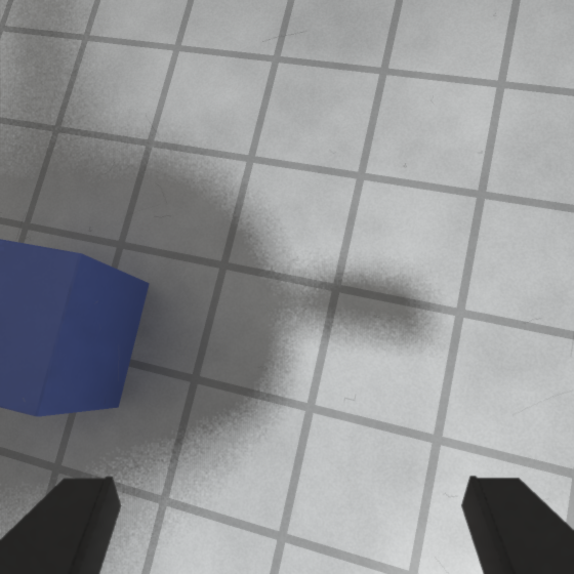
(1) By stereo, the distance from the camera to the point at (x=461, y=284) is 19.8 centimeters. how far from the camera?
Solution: 19.8 centimeters
